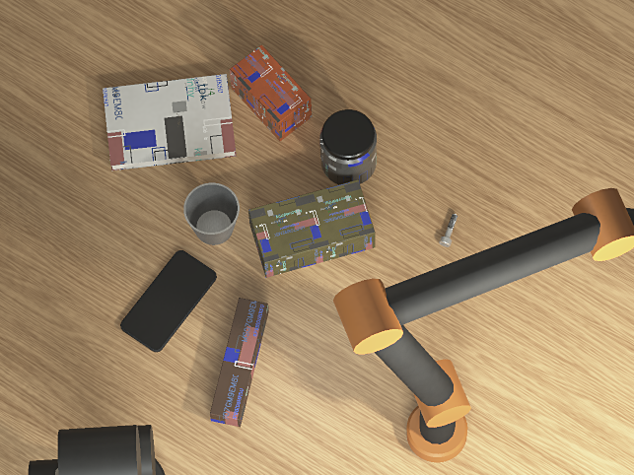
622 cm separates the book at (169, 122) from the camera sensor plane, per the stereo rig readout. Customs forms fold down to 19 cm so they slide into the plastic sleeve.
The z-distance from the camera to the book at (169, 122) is 622 cm.
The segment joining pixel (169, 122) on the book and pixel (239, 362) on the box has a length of 56 cm.
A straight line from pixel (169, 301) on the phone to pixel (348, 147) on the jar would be 48 cm long.
